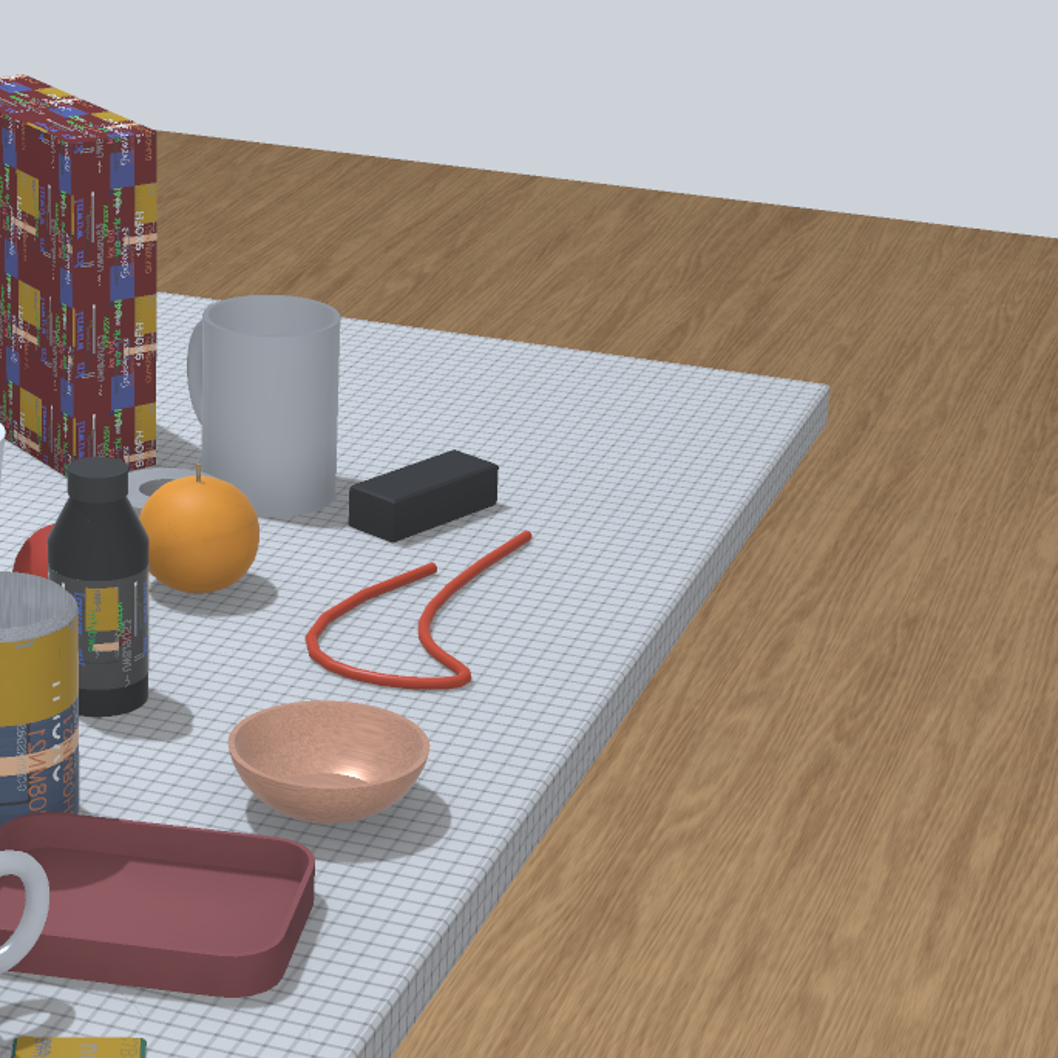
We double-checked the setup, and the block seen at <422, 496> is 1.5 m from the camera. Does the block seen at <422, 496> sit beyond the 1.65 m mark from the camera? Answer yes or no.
no
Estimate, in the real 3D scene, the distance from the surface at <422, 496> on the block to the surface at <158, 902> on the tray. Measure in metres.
0.4
